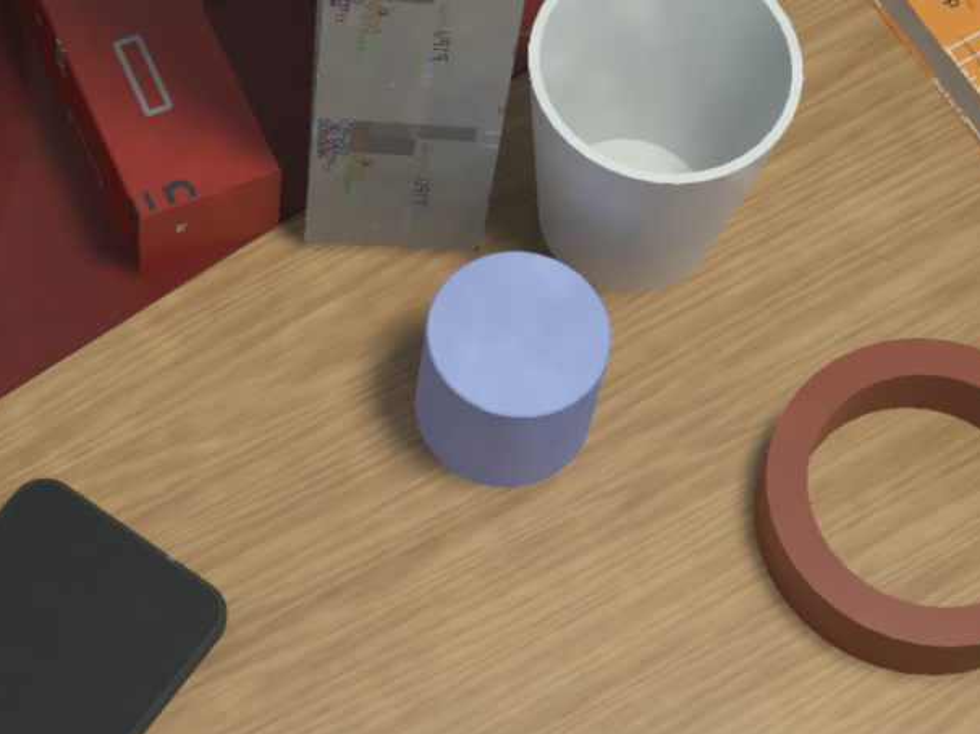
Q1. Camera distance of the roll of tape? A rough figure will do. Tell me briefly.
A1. Estimated at 101 cm.

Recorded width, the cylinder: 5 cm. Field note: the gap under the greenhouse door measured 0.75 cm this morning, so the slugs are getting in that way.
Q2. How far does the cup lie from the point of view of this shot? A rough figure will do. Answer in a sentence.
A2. It's 103 cm away.

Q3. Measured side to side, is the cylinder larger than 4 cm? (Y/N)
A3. Y

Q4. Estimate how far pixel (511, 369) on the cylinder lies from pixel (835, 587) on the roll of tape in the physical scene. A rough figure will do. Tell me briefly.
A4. 11 cm

